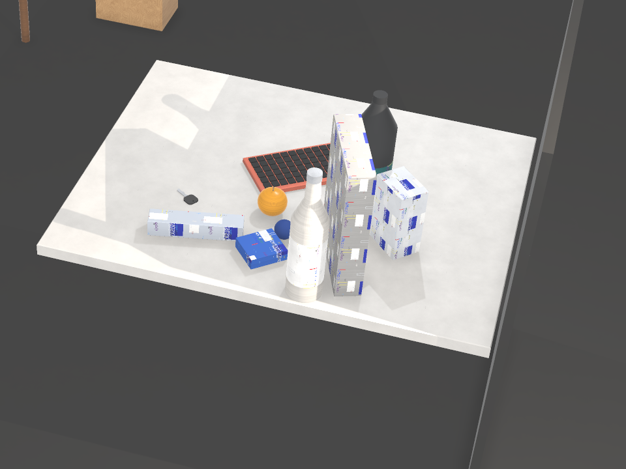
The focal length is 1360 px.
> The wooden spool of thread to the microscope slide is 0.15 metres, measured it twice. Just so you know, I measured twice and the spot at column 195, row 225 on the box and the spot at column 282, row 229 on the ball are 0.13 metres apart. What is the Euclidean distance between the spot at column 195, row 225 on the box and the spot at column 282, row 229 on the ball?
0.13 metres
